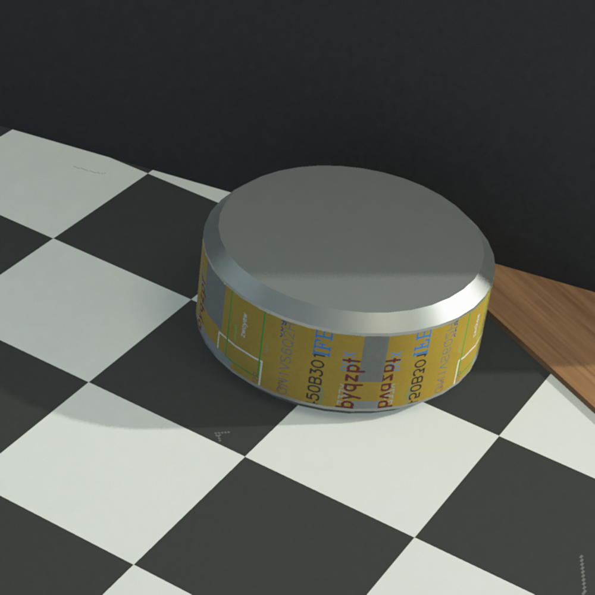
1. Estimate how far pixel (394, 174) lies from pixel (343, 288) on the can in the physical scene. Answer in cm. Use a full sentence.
Between pixel (343, 288) on the can and pixel (394, 174), the distance is 8.7 cm.
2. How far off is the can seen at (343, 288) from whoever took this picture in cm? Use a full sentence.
The camera depth at the can seen at (343, 288) is 47.2 cm.
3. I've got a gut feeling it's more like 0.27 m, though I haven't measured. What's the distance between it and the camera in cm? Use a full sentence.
The can seen at (343, 288) has a depth from the camera of 47.2 cm.
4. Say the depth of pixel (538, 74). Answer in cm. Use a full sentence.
The depth of pixel (538, 74) is 51.4 cm.
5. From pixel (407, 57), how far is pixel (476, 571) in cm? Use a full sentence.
Taking depth into account, pixel (407, 57) and pixel (476, 571) are 16.9 cm apart.
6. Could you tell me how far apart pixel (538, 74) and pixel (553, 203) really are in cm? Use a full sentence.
Between pixel (538, 74) and pixel (553, 203), the distance is 4.3 cm.
